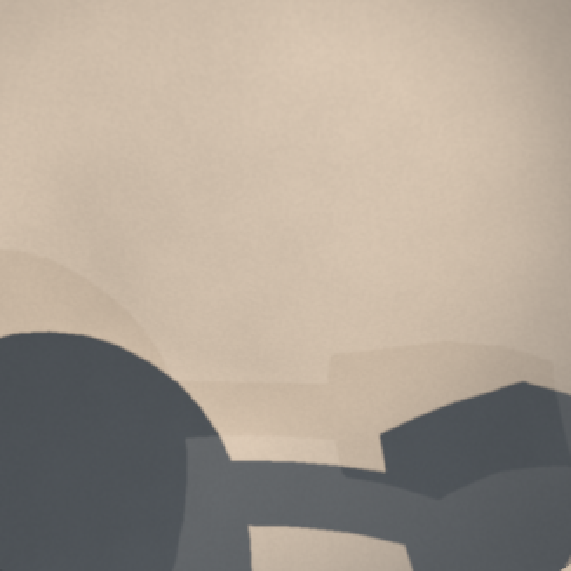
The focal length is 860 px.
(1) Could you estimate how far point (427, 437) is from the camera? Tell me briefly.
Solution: 15.4 cm from the camera.
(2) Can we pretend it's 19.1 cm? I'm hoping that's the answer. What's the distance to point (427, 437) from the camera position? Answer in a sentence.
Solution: I'd estimate 15.4 cm.
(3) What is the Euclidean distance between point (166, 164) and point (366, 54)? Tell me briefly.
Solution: Around 3.3 cm, point to point.
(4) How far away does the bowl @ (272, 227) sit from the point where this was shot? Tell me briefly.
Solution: Approximately 13.6 cm.
